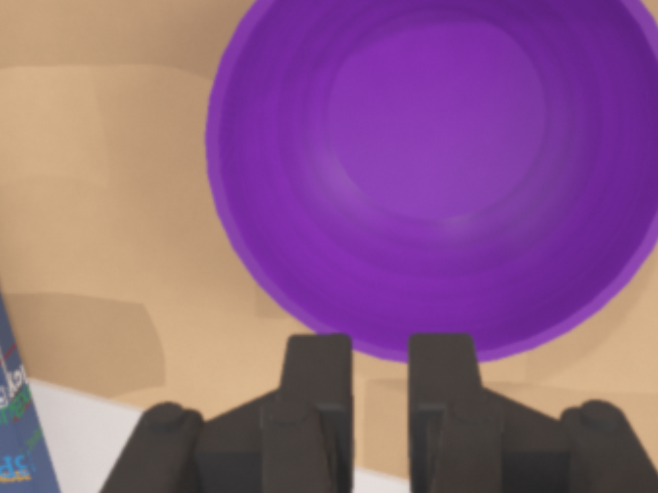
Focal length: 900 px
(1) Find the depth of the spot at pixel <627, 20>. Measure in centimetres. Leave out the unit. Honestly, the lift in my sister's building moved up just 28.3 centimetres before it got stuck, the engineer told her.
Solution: 17.9
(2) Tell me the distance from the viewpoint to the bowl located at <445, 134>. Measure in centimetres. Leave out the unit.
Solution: 22
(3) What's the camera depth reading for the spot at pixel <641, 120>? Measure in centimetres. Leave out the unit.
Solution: 19.4
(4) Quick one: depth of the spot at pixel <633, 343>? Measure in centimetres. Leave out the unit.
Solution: 24.3
